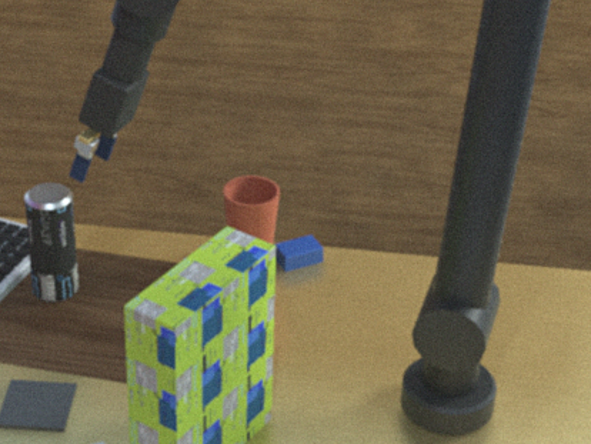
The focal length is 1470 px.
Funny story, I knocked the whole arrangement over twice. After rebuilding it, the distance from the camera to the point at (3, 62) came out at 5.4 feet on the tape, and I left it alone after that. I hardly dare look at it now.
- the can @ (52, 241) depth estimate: 4.2 feet
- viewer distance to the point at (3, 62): 5.4 feet
